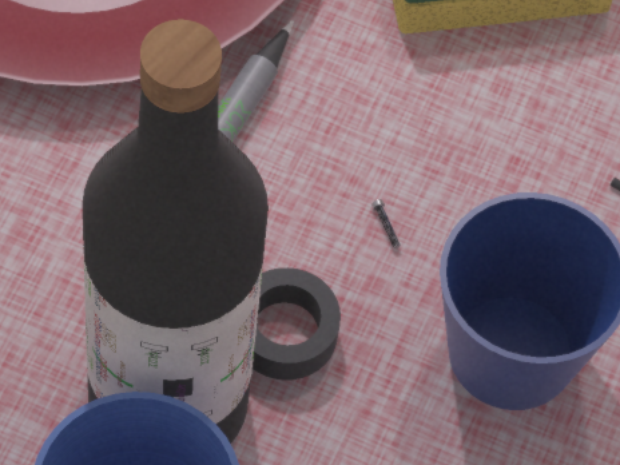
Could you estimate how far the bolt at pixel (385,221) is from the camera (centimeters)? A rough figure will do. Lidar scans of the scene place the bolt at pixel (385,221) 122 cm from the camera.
122 cm
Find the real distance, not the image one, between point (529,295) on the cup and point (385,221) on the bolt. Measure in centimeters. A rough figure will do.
8 cm
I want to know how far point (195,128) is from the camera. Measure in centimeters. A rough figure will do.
93 cm
